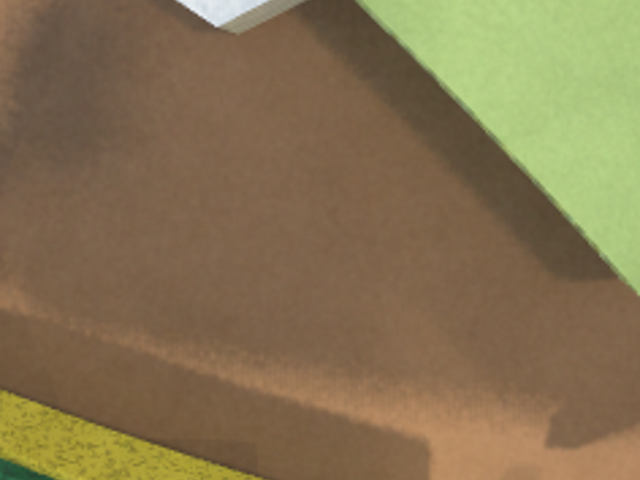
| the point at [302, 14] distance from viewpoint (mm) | 126 |
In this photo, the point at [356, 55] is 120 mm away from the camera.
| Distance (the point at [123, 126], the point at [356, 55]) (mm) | 38 |
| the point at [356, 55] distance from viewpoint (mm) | 120 |
